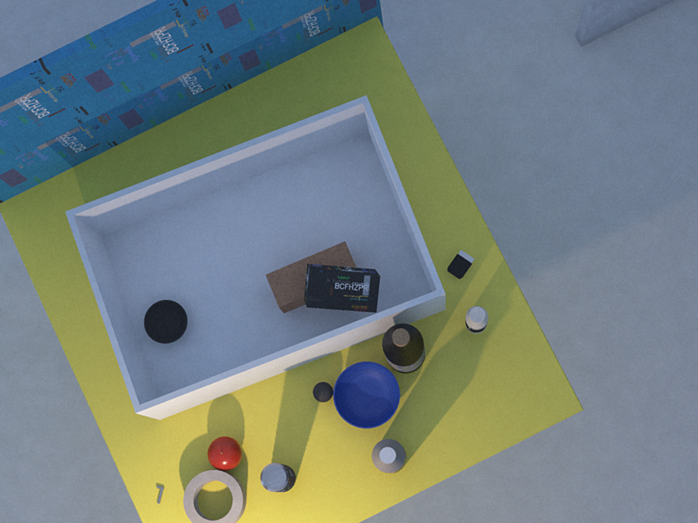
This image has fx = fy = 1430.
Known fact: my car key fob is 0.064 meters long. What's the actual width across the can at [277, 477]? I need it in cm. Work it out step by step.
Depth ≈ 262.6 cm
Edge pixels: (278, 463), (278, 491)
Size in the image = 491 − 463 = 28 px
Real size = depth × size in the image / focal length = 262.6 × 28 / 1430 = 5.1 cm
